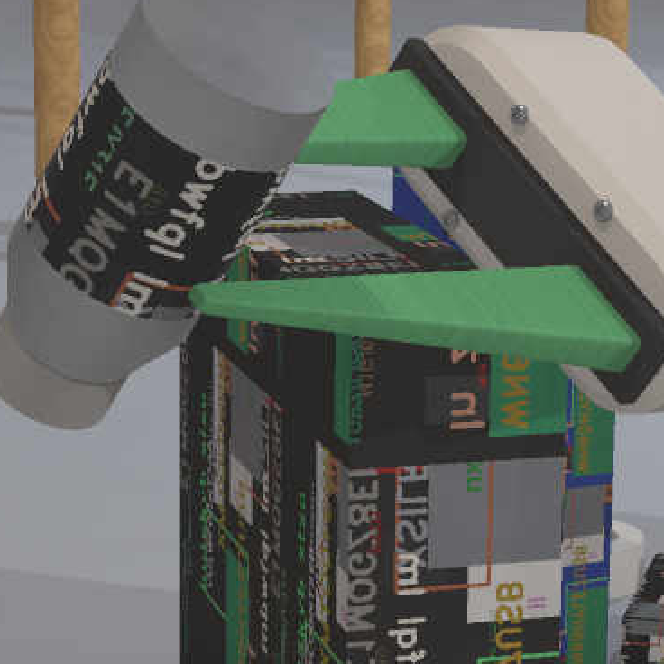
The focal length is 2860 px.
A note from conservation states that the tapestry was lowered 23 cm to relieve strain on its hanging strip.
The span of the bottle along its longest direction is 9.9 cm.
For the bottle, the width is 4.2 cm.
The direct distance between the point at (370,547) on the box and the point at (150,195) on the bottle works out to 23.1 cm.
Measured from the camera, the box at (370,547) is 77 cm away.
